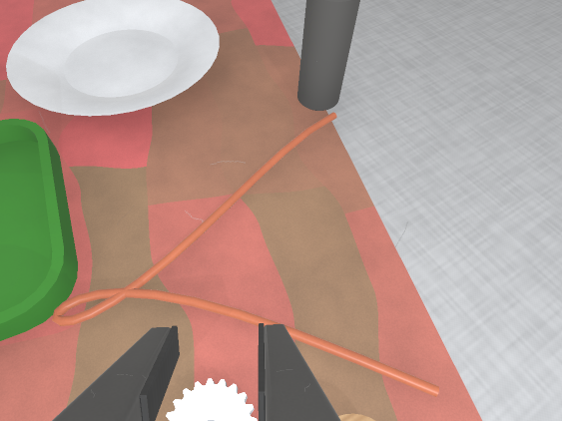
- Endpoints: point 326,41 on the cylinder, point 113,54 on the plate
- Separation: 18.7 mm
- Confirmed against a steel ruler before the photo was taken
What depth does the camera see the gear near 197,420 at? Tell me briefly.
It's roughly 15.2 cm from the lens.
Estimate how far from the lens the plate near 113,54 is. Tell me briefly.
Around 30.5 cm.
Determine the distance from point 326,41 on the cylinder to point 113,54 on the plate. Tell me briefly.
About 18.7 cm, going by the photo. Is 18.7 mm a typo?
